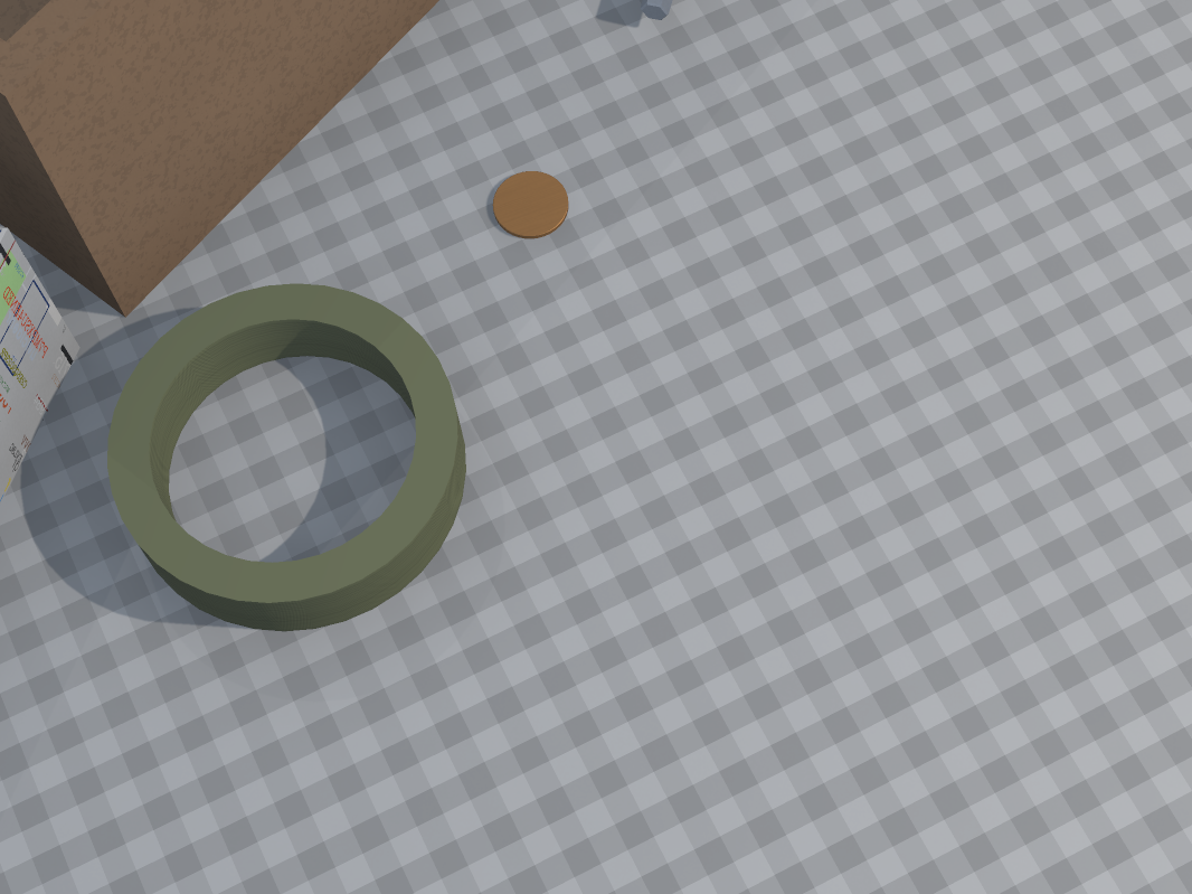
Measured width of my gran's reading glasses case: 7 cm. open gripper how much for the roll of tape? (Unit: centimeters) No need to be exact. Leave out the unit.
10
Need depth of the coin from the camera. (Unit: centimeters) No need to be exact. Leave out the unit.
64
